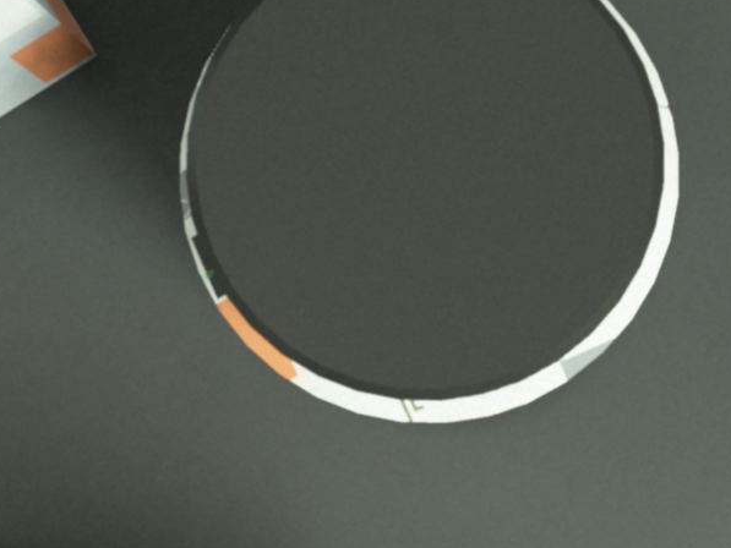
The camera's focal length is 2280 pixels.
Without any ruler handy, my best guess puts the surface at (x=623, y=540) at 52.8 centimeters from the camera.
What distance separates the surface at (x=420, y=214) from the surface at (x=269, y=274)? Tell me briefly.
Estimated: 2.7 centimeters.
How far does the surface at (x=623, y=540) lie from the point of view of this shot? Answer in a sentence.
I'd estimate 47.4 centimeters.
